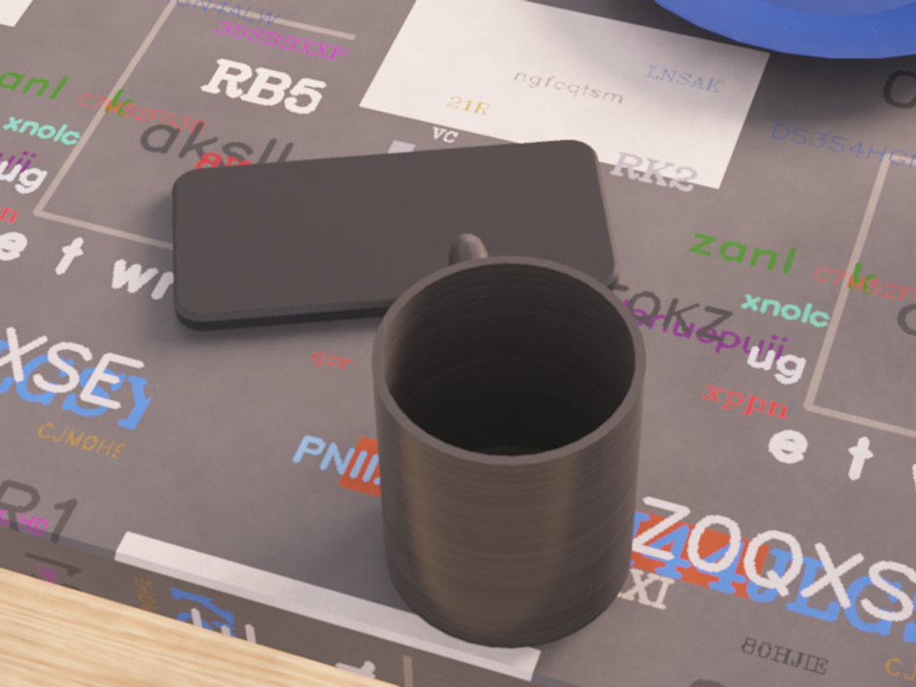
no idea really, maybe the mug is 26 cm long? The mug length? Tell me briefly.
The true length of the mug, not its pixel size, is 12 cm.
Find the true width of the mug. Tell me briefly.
Width-wise, the mug comes in at 8 cm.
